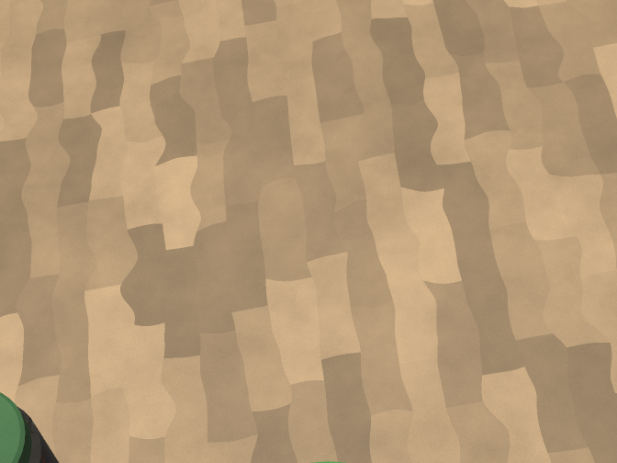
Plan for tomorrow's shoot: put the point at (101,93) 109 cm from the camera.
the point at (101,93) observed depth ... 92 cm
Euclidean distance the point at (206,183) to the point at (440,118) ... 16 cm
